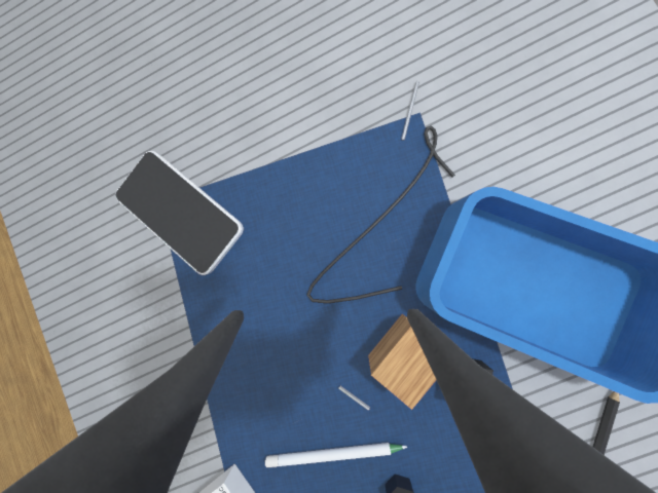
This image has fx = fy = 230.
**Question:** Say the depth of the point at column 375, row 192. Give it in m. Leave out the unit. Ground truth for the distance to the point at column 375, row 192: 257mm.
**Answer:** 0.257

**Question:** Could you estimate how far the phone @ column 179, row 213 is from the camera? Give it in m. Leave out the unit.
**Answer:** 0.272

